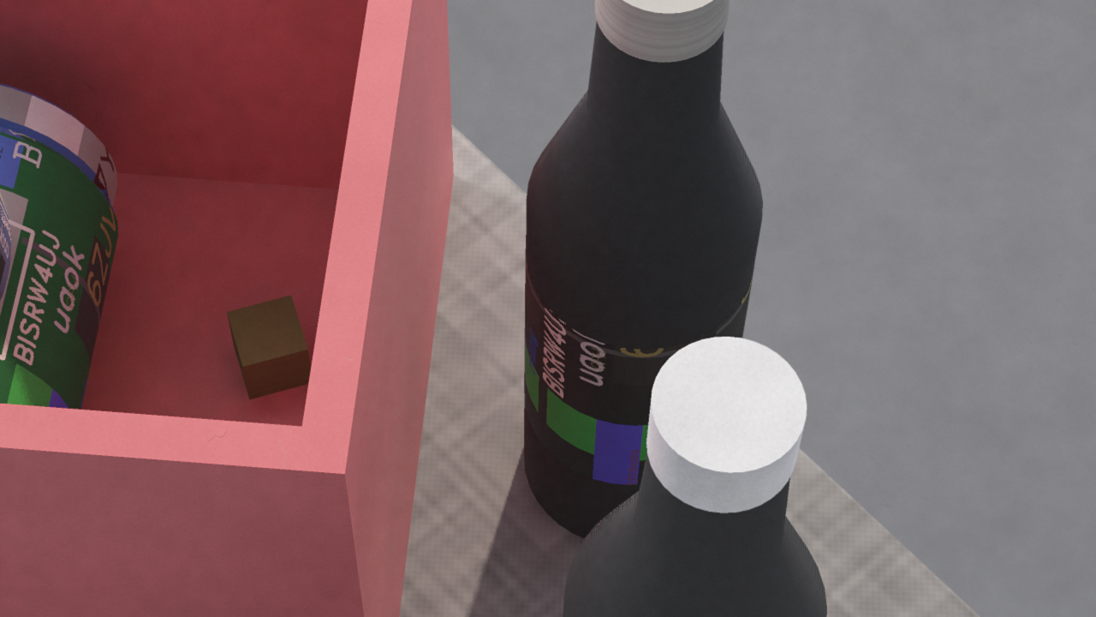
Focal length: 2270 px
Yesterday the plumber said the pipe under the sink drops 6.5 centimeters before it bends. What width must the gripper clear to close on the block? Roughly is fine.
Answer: 2 centimeters.
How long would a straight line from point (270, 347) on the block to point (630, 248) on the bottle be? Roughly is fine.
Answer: 17 centimeters.
